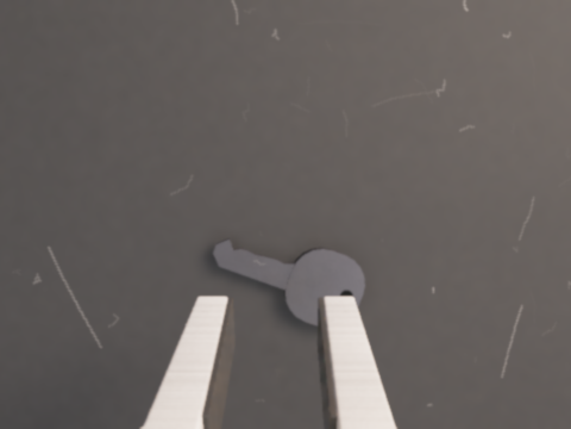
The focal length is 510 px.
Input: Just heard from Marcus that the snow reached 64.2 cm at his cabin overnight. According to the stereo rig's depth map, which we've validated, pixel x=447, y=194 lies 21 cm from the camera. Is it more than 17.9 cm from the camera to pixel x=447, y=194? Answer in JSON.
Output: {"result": true}
